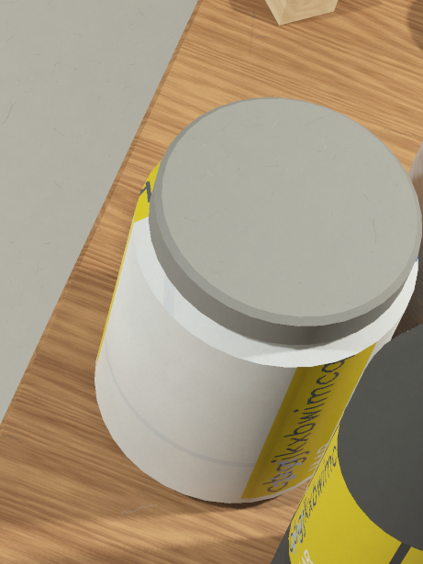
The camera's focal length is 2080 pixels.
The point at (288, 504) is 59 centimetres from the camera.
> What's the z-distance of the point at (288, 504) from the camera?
59 centimetres
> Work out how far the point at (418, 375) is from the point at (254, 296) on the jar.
6.3 centimetres
